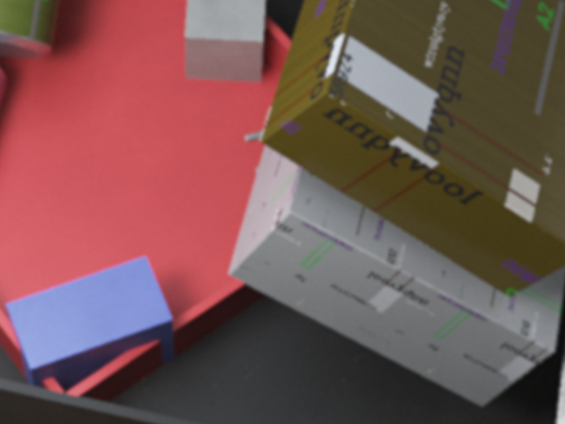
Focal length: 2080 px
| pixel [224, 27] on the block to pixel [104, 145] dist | 0.096 m |
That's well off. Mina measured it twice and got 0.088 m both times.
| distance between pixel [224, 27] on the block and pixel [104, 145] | 0.088 m |
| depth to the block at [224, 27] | 1.073 m |
